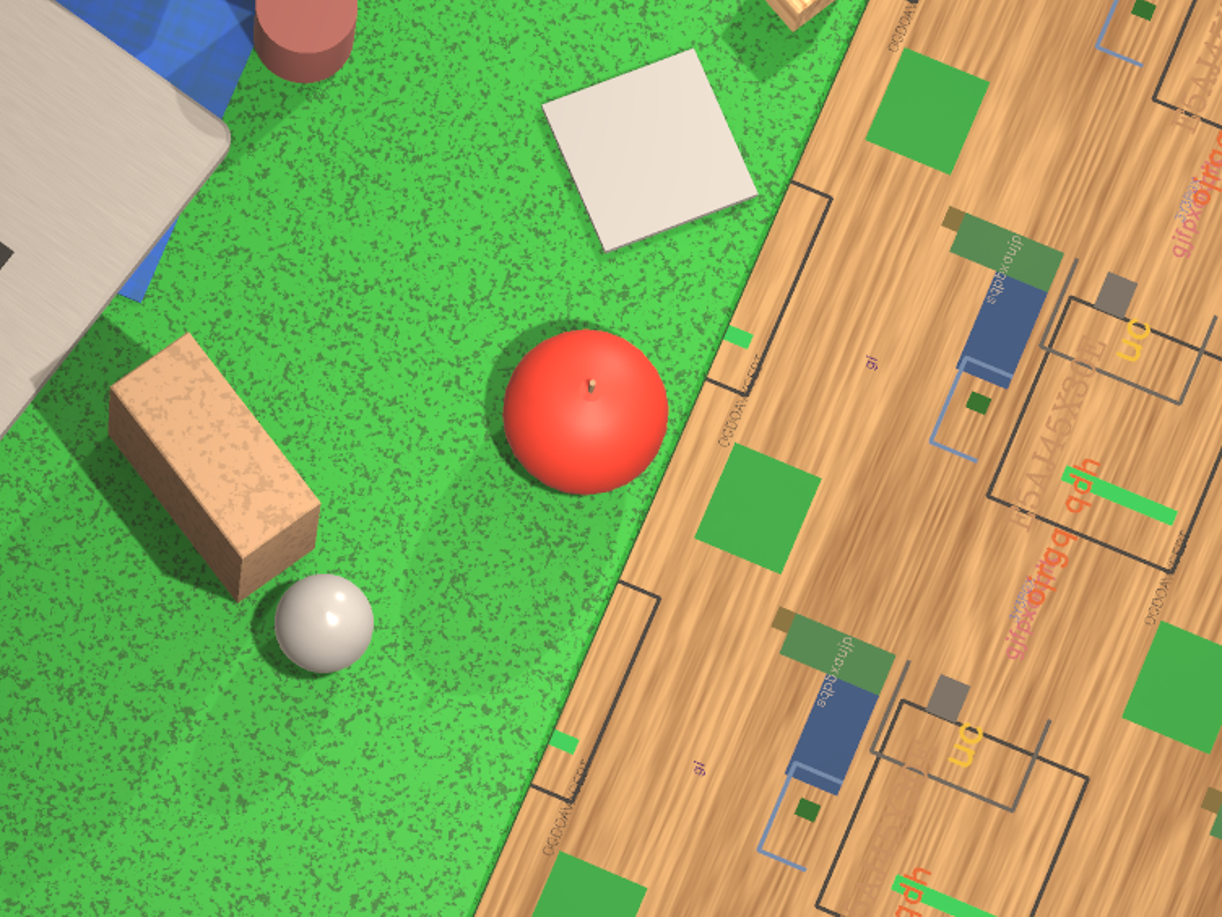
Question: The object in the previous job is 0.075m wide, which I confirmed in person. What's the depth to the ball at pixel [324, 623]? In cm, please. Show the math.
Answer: Real span ≈ 3.9 cm
Opposite edges: (275, 623), (372, 623)
Apparent span = 372 − 275 = 97 px
Focal length ≈ 7740 px
Distance = focal length × real span / apparent span = 7740 × 3.9 / 97 = 311.2 cm
